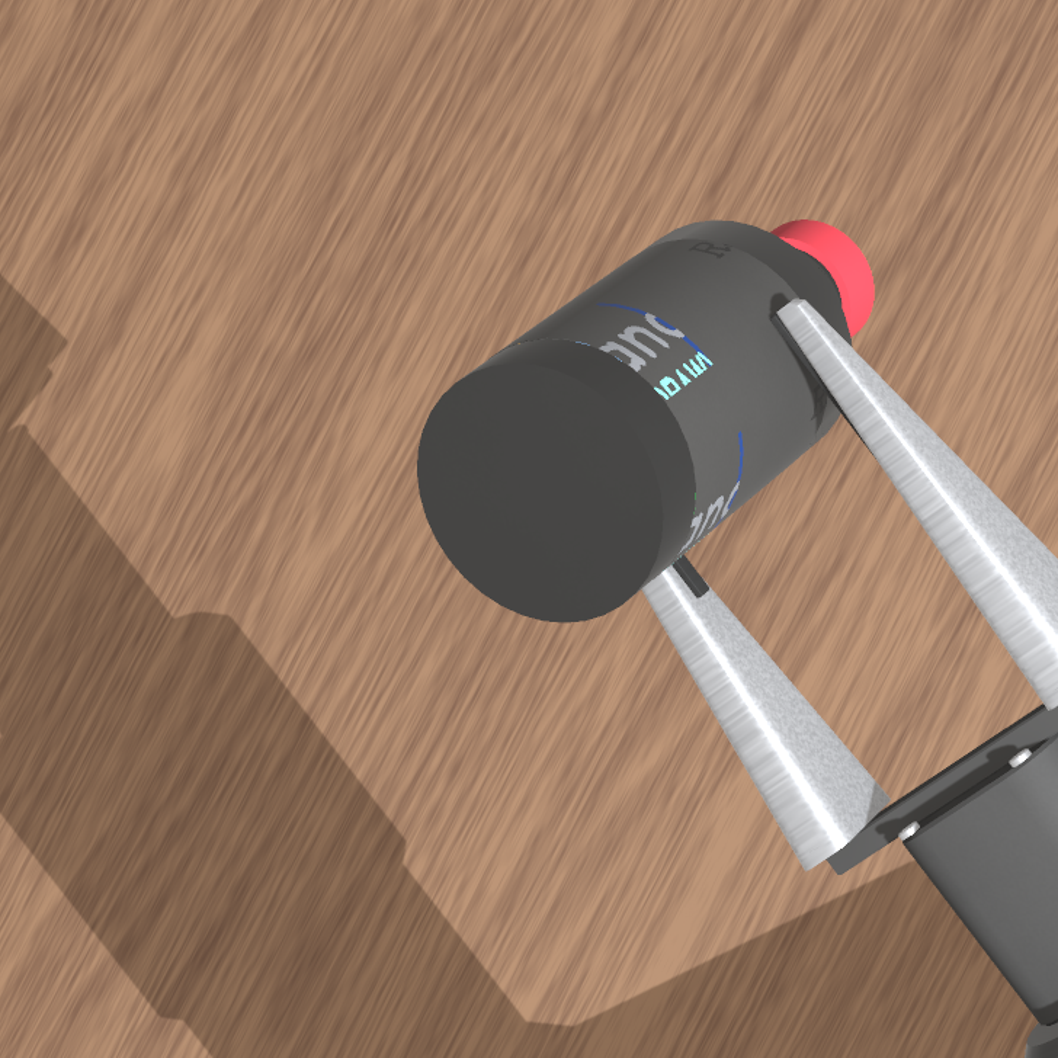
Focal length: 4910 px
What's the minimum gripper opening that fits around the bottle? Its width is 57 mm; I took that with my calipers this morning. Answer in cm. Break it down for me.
Actual size = 5.7 cm (given)
Answer: 5.7 cm
